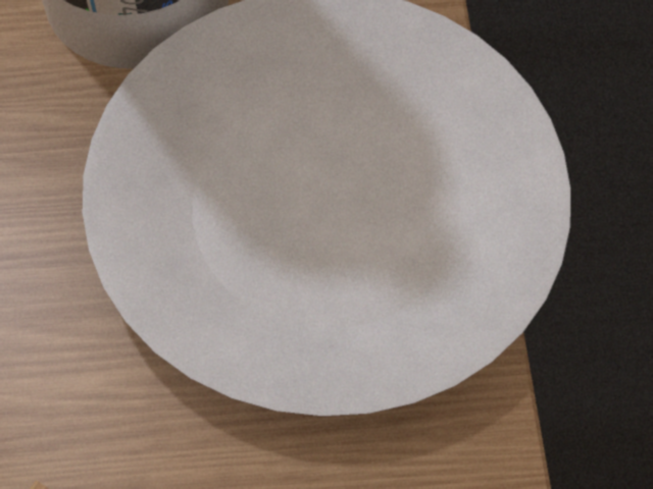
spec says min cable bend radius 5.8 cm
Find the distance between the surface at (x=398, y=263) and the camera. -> 49.6 cm
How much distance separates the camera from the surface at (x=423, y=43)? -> 53 cm
